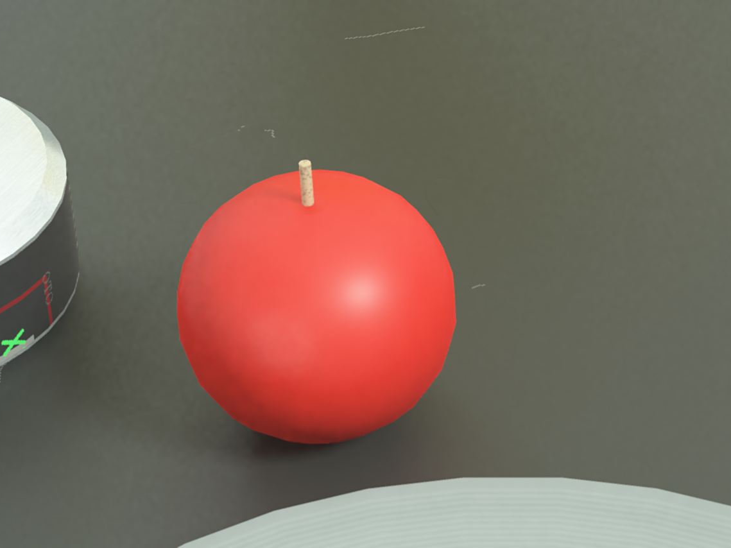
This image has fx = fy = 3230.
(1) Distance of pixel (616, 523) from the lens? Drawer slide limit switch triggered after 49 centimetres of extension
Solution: About 64.8 centimetres.
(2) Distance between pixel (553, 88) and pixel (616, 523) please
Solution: About 18.5 centimetres.
